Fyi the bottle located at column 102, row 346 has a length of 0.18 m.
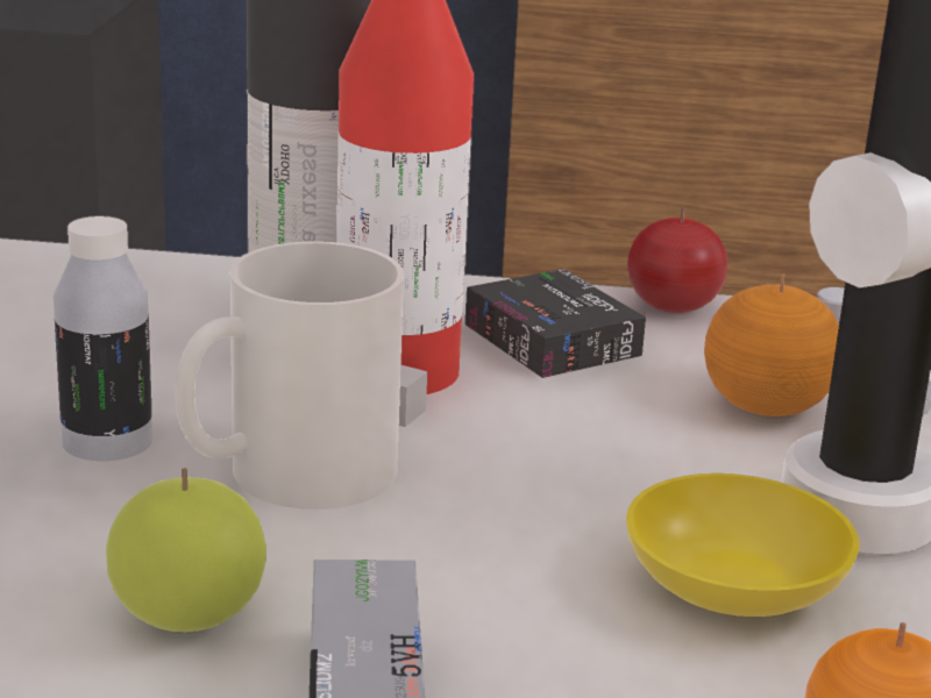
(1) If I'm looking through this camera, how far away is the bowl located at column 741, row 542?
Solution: That's 1.158 m.
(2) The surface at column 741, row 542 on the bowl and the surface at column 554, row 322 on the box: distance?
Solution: 0.327 m
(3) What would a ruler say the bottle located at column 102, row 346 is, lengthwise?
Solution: 0.18 m end to end.
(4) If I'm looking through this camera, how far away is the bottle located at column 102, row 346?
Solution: 1.202 m from the camera.
